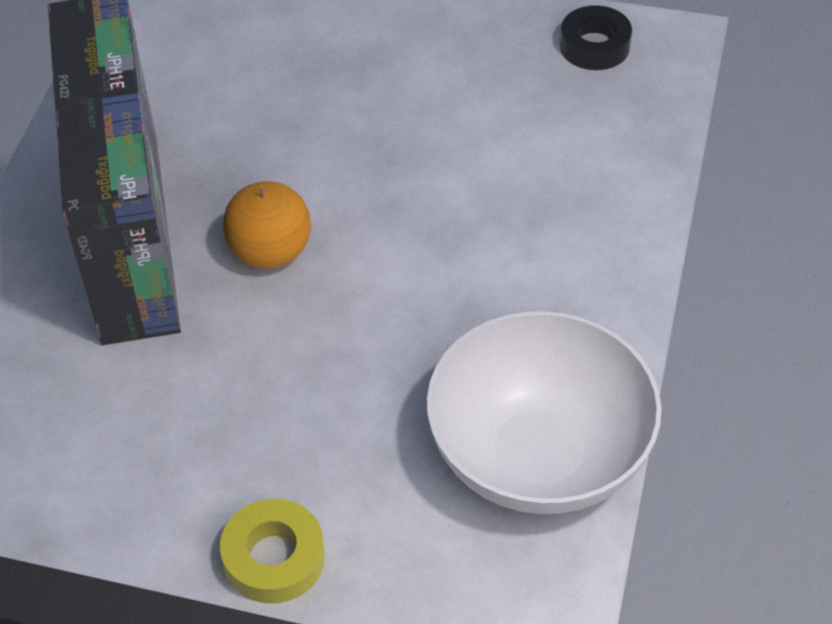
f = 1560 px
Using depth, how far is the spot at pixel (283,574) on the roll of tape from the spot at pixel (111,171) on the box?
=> About 28.4 cm
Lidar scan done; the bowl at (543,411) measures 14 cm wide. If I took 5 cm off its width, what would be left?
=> 9 cm
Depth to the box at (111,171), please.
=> About 96.1 cm
